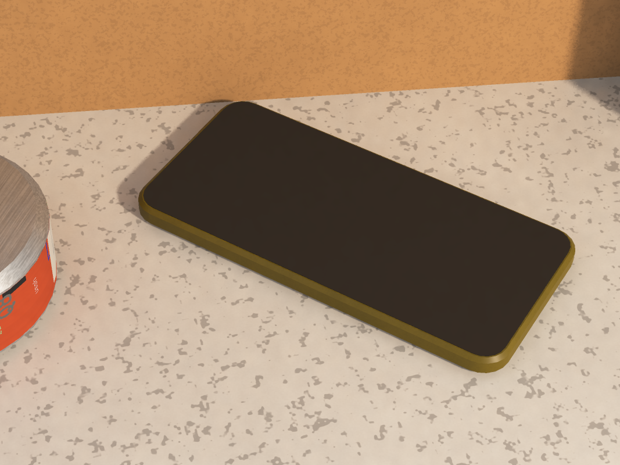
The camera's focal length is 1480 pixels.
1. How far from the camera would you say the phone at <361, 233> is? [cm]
The camera is 54.1 cm from the phone at <361, 233>.
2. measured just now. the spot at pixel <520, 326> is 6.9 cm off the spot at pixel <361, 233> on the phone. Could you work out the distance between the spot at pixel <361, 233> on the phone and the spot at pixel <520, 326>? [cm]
6.9 cm, as you mentioned.
